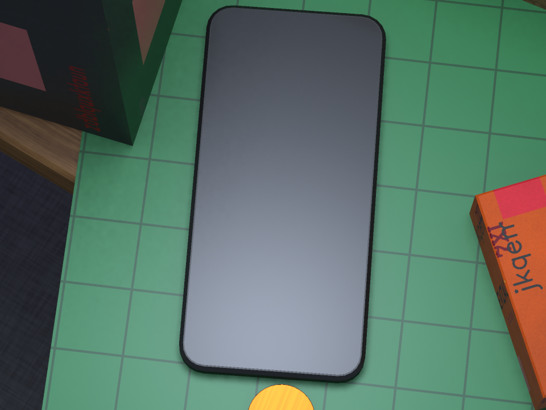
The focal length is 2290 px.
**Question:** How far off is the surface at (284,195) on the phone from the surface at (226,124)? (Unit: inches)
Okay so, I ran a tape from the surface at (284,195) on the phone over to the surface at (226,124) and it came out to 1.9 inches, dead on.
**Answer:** 1.9

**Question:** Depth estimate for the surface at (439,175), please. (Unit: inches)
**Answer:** 46.9

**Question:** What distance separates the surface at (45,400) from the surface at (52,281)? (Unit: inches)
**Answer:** 39.6

